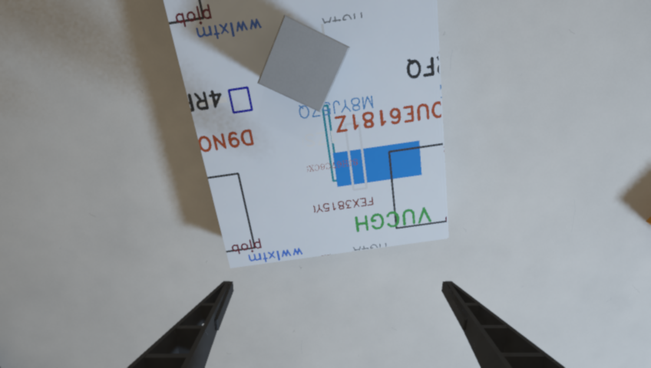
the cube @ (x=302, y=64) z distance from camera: 16.8 centimeters
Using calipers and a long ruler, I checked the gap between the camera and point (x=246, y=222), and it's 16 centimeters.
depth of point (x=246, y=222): 16 centimeters
